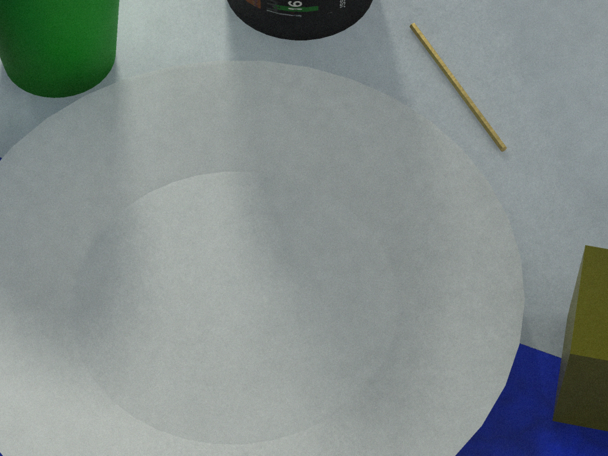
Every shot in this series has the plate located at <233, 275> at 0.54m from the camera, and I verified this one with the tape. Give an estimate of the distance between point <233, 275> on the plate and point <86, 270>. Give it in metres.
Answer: 0.05m.
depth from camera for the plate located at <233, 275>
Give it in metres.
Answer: 0.54m.
